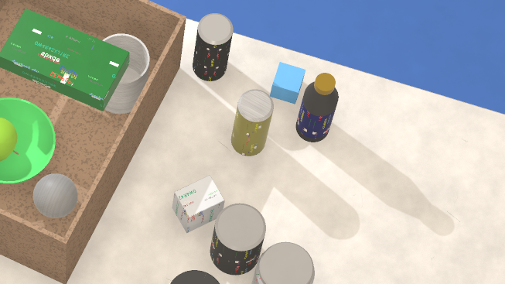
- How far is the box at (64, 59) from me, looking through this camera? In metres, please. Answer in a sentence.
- Its depth is about 2.92 meters.
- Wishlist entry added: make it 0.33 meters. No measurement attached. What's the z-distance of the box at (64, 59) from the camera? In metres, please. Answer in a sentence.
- I'd estimate 2.92 meters.
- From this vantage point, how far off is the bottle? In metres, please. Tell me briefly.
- 2.93 meters from the camera.
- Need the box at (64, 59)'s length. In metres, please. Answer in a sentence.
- My estimate is 0.18 meters.
